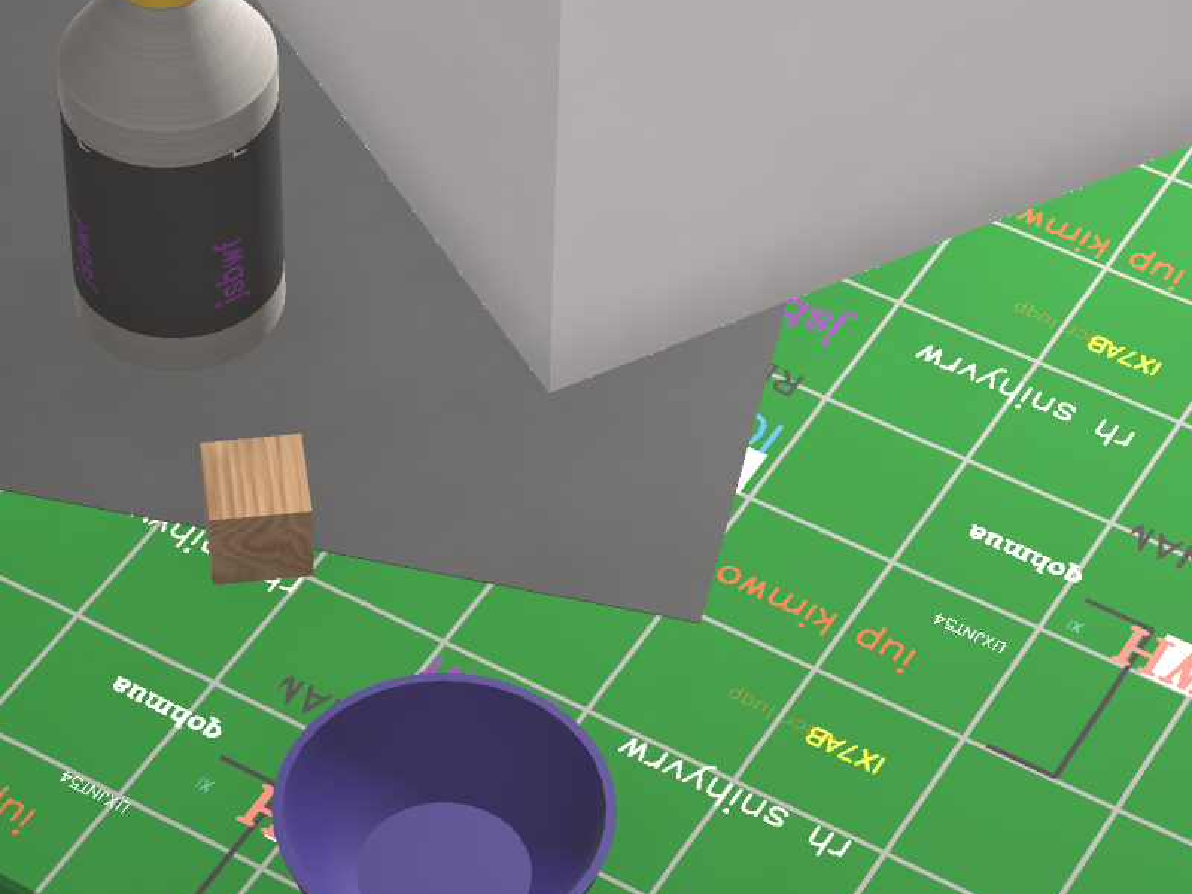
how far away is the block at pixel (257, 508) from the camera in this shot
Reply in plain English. The distance between the lens and the block at pixel (257, 508) is 1.29 meters.
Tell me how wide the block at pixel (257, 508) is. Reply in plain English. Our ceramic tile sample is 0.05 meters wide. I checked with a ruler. The true width of the block at pixel (257, 508) is 0.03 meters.
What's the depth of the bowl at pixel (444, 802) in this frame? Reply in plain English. The distance from the camera to the bowl at pixel (444, 802) is 1.25 meters.
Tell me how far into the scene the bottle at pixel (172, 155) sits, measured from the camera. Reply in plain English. Measured from the camera, the bottle at pixel (172, 155) is 1.3 meters away.
